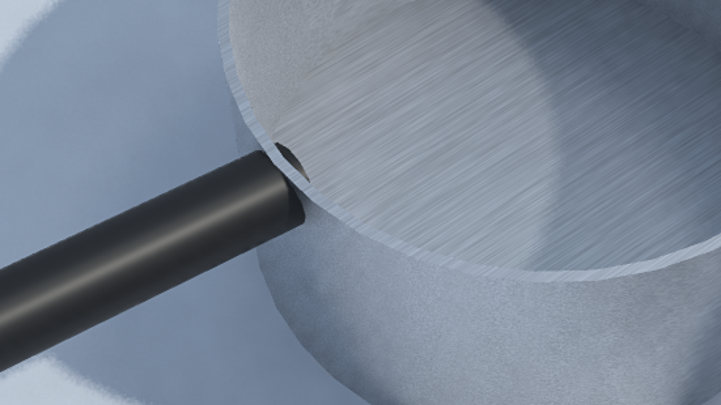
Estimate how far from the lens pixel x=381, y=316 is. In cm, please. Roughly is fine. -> about 55 cm
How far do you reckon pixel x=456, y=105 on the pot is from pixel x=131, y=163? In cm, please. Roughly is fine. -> about 10 cm
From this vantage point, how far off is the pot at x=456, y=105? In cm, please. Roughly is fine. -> about 64 cm
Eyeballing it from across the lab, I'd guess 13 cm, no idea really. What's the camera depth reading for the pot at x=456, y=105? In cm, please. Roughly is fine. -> about 64 cm
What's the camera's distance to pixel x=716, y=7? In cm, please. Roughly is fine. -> about 64 cm
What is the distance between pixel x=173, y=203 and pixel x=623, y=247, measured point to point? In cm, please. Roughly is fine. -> about 16 cm
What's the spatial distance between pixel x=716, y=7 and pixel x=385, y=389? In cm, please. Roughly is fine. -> about 16 cm
